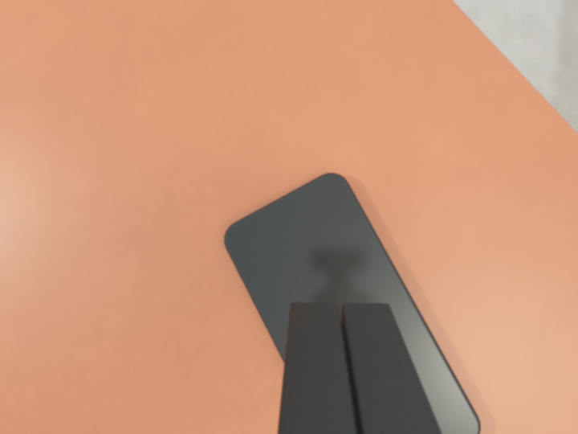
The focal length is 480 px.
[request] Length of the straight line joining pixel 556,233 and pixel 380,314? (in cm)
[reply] 20.2 cm
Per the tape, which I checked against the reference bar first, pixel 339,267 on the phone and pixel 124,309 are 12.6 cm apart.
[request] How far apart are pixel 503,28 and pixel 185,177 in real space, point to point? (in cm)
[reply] 80.3 cm
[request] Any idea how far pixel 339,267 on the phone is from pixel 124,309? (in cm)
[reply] 12.6 cm
